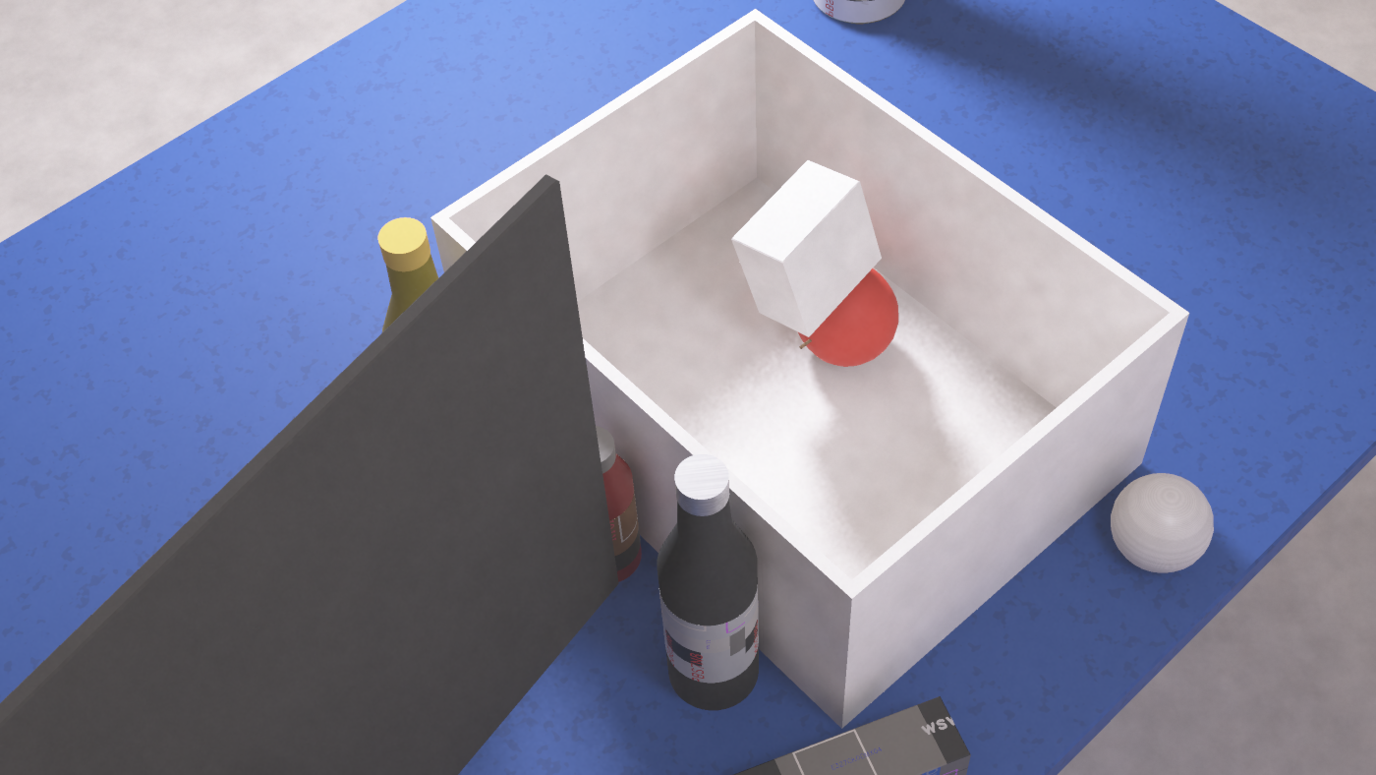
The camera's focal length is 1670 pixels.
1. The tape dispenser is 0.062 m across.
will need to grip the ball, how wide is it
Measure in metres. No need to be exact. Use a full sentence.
For the ball, the width is 0.06 m.
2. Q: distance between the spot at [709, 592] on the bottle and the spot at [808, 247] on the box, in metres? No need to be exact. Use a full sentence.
The distance from the spot at [709, 592] on the bottle to the spot at [808, 247] on the box is 0.27 m.
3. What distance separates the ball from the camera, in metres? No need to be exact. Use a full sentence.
Seen from the camera, the ball lies at a depth of 1.09 m.
